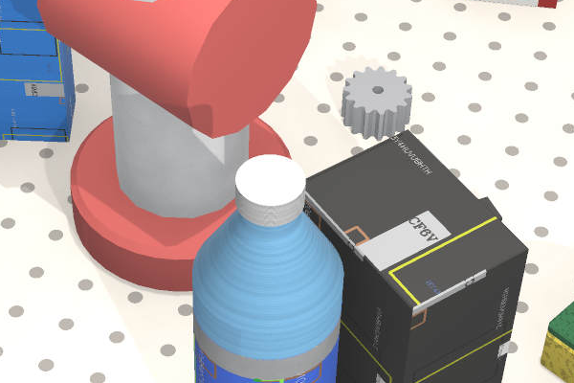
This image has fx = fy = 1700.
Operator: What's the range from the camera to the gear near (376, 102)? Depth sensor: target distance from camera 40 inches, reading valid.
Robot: 40 inches, going by the figure you gave.
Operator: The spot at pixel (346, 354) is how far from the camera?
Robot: It's 32.5 inches away.
